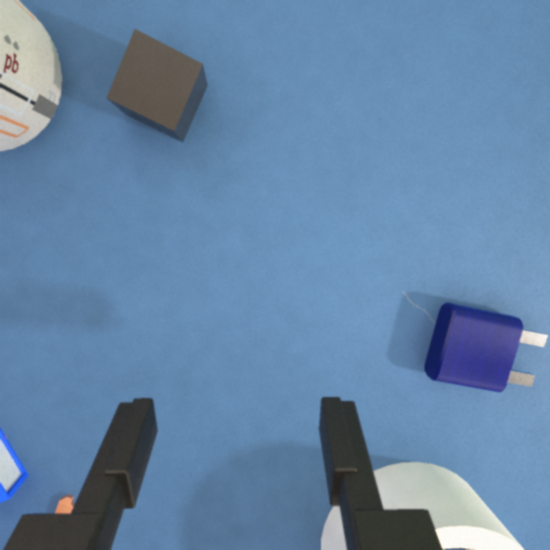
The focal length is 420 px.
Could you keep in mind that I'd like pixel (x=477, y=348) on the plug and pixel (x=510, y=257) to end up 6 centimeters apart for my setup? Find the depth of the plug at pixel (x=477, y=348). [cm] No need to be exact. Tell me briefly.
The plug at pixel (x=477, y=348) sits about 21 centimeters away.
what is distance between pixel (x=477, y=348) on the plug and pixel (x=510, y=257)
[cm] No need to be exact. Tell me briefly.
My estimate is 5 centimeters.
